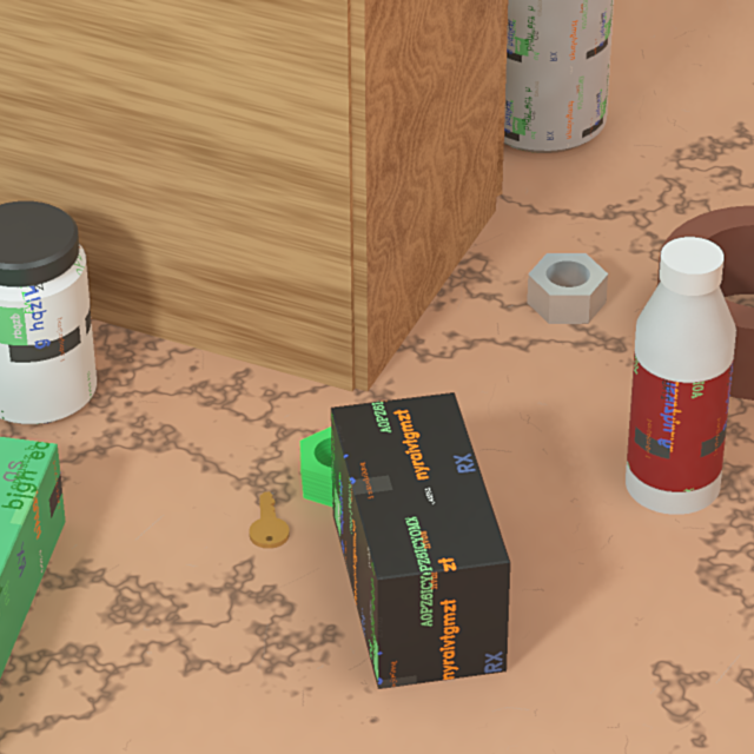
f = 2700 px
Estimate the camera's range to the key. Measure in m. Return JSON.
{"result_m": 1.37}
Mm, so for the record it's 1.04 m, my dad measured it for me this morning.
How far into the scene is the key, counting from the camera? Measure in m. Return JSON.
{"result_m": 1.04}
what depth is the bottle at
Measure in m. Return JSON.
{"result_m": 1.01}
